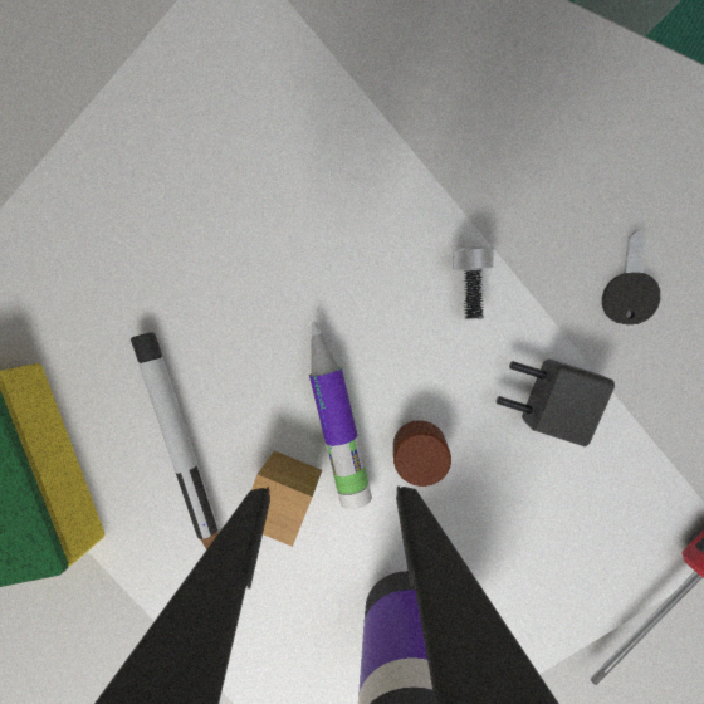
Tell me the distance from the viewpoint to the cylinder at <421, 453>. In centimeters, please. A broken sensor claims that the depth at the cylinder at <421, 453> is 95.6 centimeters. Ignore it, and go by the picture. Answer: Around 19.7 cm.
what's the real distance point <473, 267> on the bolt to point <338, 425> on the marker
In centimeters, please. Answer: My estimate is 10.1 cm.
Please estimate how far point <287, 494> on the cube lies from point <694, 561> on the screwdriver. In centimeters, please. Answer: Straight line: 20.8 cm.
